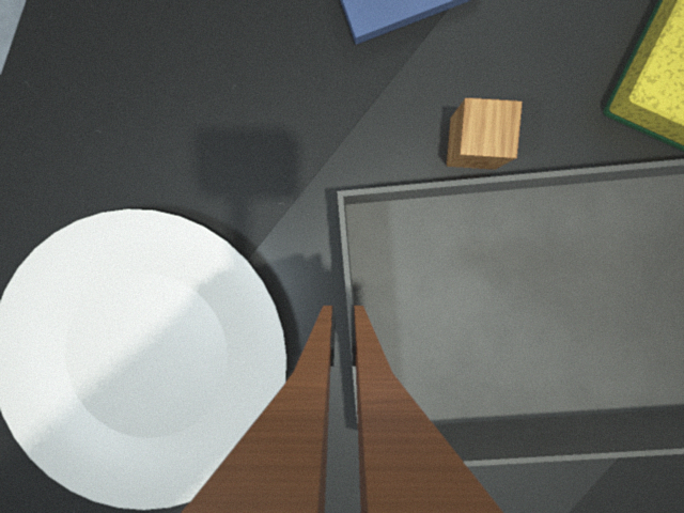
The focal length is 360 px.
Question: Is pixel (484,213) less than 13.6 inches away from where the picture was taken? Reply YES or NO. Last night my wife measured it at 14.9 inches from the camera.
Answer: NO.

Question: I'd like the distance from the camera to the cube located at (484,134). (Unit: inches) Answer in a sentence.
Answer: The camera is 13 inches from the cube located at (484,134).

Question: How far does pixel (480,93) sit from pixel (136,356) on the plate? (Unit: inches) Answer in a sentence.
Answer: I get 18.4 inches.

